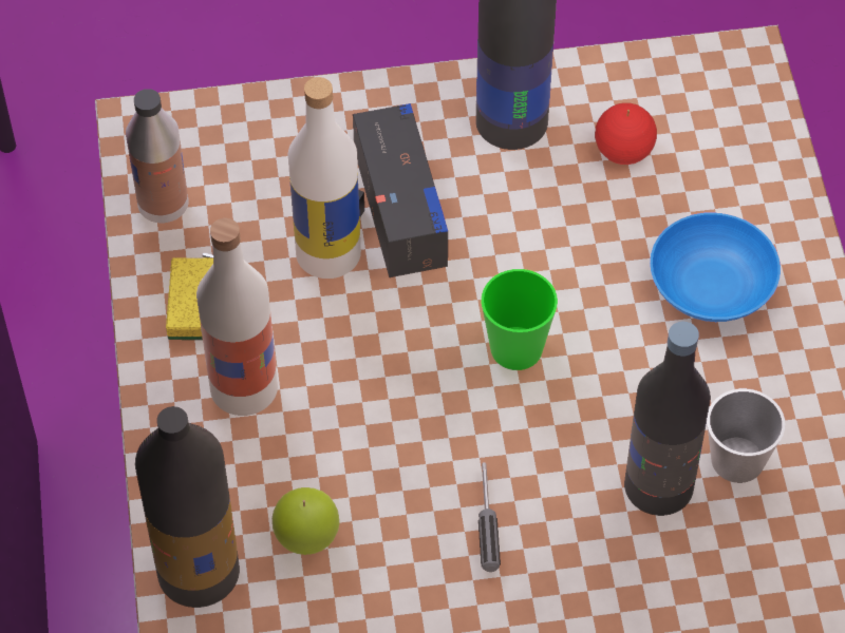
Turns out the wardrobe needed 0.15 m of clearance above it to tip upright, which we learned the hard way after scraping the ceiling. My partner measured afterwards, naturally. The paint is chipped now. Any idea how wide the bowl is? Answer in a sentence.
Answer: Measured across, the bowl comes to 0.15 m.
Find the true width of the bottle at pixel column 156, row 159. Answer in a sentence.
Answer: Width-wise, the bottle at pixel column 156, row 159 comes in at 0.06 m.
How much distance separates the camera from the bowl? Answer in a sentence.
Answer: The bowl is at a depth of 2.75 m.
